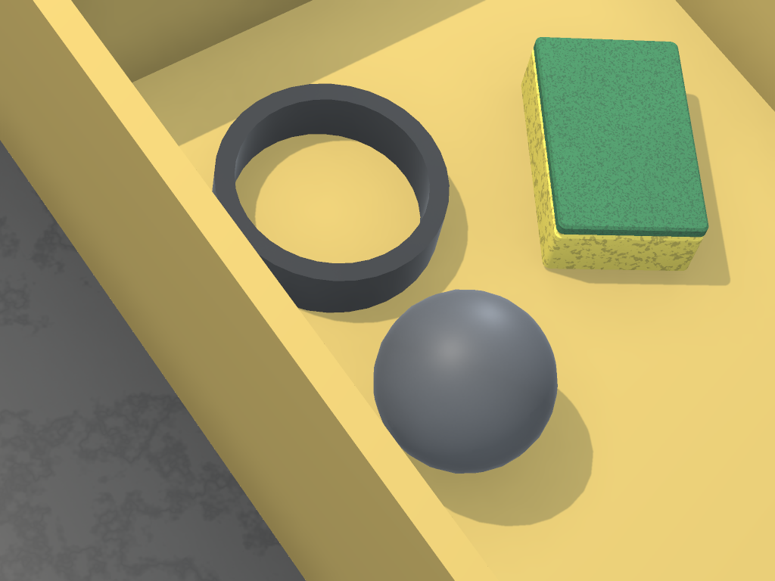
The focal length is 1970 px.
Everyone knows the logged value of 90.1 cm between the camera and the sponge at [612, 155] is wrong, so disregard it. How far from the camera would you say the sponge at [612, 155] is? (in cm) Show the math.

Physical size ~ 9.7 cm
Edge pixels: (600, 39), (628, 269)
Size in the image = sqrt((628 - 600)**2 + (269 - 39)**2) = 232 px
Depth = focal length * physical size / size in the image = 1970 * 9.7 / 232 = 82.4 cm
